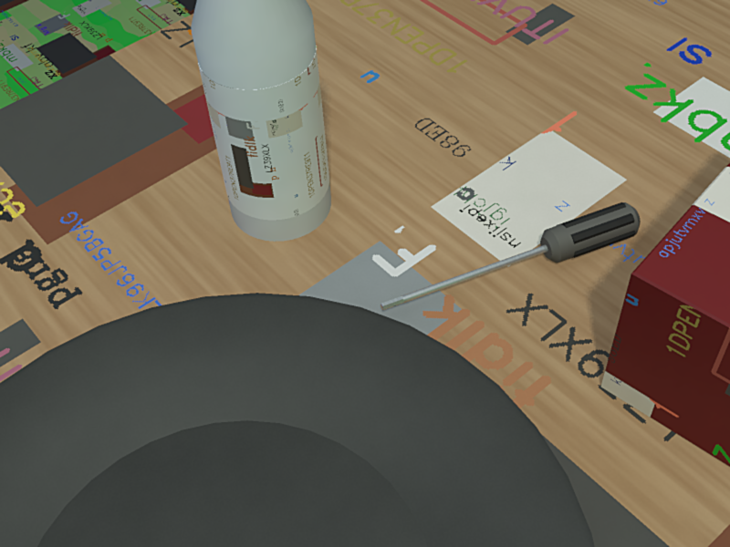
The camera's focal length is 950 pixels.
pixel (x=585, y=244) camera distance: 0.429 meters.
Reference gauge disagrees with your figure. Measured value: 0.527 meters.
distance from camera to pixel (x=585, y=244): 0.527 meters.
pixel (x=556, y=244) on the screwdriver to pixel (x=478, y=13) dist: 0.246 meters.
